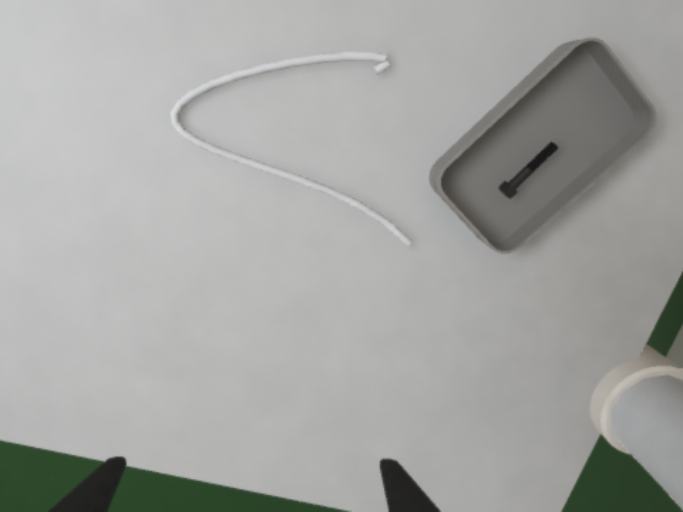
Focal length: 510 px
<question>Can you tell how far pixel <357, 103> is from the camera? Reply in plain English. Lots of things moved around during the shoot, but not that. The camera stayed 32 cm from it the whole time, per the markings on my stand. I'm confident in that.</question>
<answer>The answer is 32 cm.</answer>
